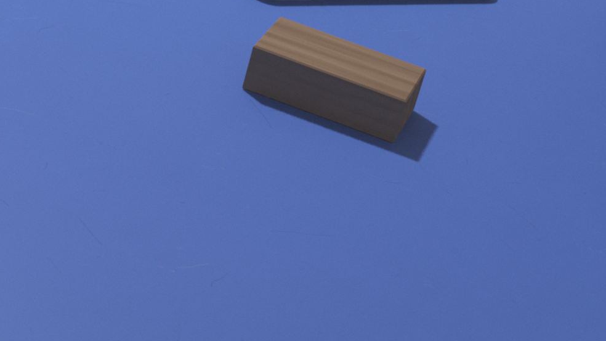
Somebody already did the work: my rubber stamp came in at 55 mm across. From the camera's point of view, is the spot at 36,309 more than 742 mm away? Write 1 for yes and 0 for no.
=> 0
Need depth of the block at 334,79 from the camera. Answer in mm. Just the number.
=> 726
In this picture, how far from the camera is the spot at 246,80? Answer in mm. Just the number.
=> 737
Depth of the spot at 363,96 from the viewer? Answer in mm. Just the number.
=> 725
